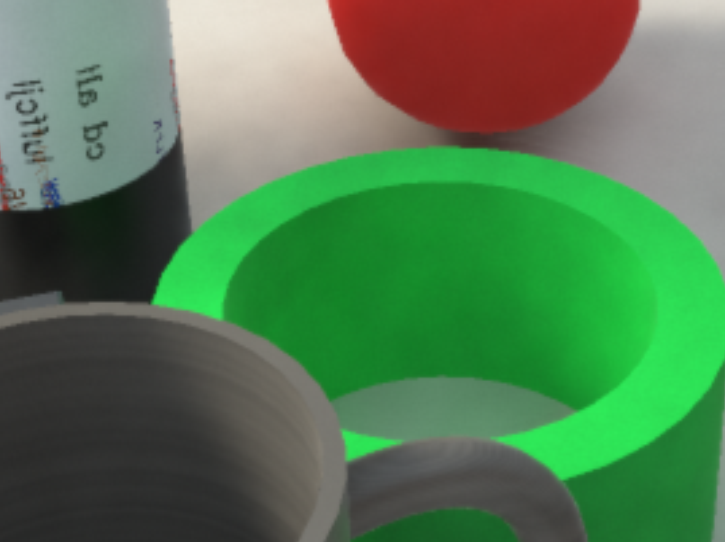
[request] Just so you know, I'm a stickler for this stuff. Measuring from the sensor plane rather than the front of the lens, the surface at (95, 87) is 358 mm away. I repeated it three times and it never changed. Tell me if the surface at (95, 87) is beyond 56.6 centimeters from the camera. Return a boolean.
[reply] False
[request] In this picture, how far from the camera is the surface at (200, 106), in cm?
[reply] 47.7 centimeters.
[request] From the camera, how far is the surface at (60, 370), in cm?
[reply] 27 centimeters.
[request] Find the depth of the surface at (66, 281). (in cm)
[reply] Depth: 37.9 centimeters.
